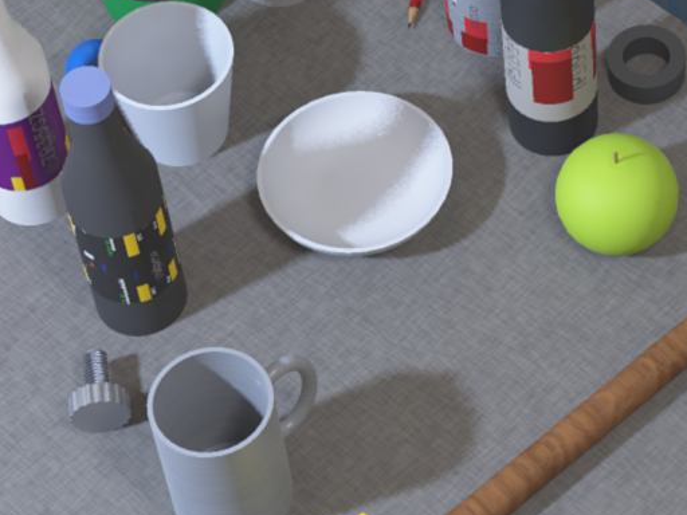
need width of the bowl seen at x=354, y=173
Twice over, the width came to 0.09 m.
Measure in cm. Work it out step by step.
True size = 9.0 cm (as stated)
No estimate is needed, so the answer is 9.0 cm.
